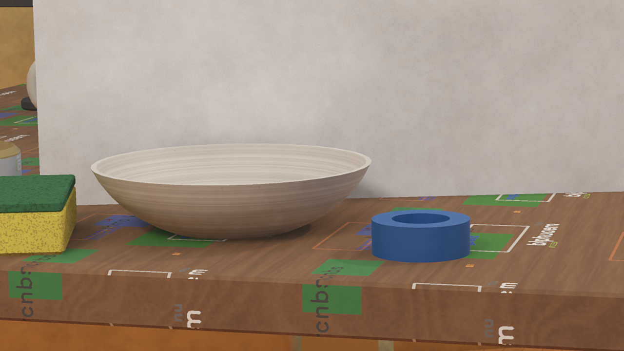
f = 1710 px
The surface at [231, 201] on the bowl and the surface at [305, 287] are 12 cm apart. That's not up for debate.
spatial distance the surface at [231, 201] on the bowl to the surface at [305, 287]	12 cm.
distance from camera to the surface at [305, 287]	117 cm.
